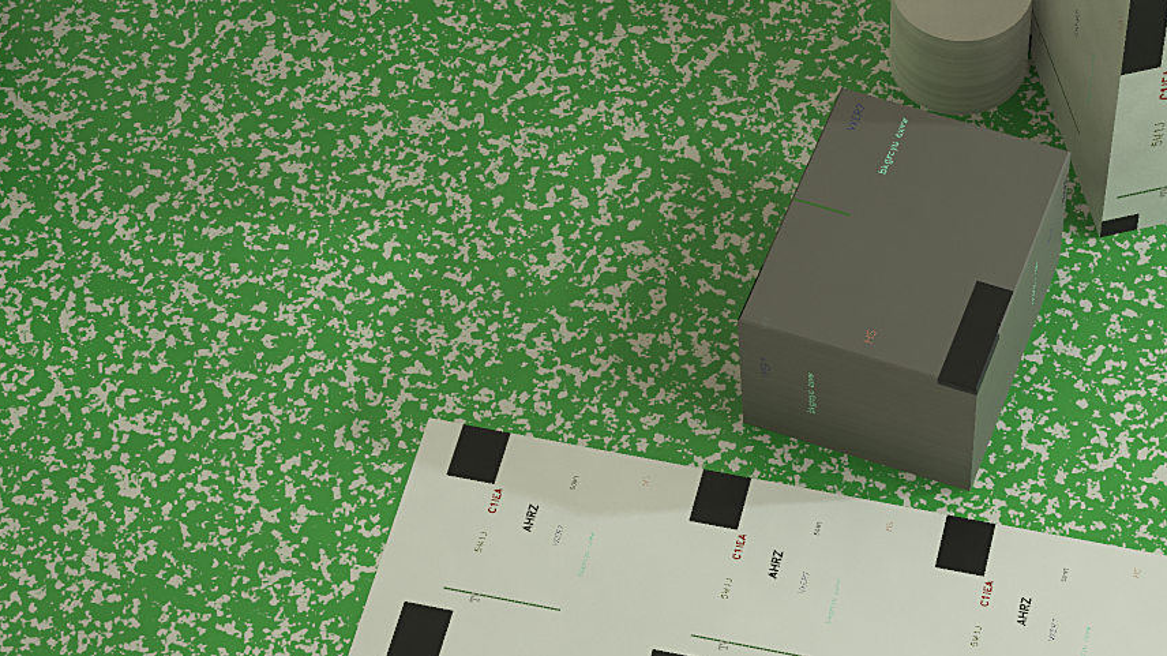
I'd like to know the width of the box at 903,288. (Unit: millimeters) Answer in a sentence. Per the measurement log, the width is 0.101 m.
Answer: The box at 903,288 measures 101 millimeters across.
